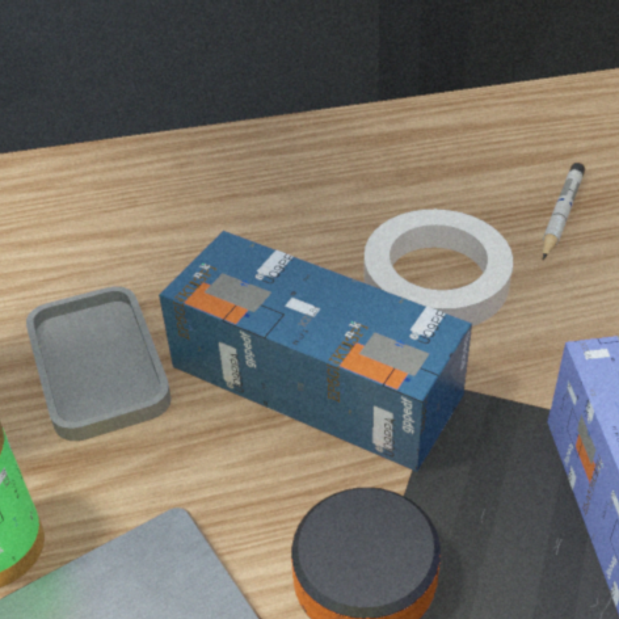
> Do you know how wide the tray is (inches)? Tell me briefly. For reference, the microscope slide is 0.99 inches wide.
About 3.1 inches.
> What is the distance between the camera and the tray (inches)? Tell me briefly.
27 inches or so.
